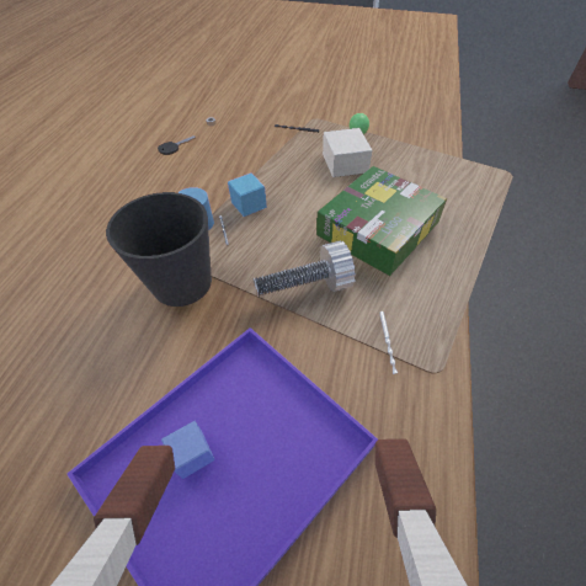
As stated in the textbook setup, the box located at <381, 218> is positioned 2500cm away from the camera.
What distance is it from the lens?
It looks closer to 41.1cm, so I'd double-check that 2500cm.
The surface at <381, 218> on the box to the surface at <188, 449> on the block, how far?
29.3cm
